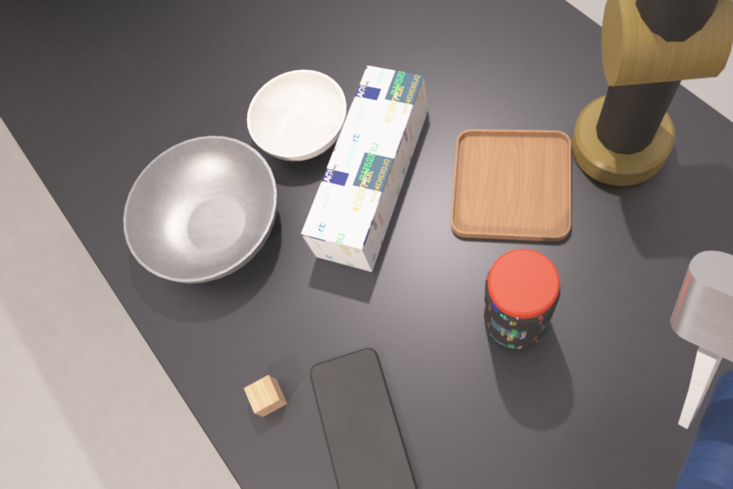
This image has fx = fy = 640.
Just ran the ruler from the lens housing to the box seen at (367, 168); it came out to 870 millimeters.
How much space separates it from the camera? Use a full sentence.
In camera coordinates, the box seen at (367, 168) has a depth of 870 millimeters.

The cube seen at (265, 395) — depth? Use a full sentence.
The z-distance from the camera to the cube seen at (265, 395) is 829 millimeters.

